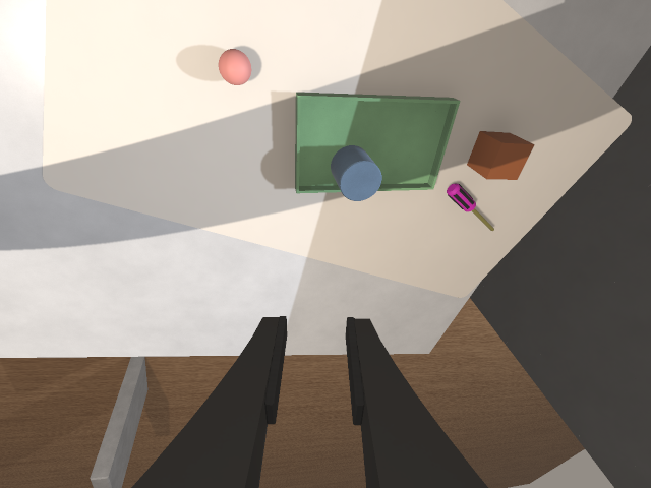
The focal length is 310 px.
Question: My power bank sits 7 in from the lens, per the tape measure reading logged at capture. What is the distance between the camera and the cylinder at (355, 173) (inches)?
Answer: 12.1

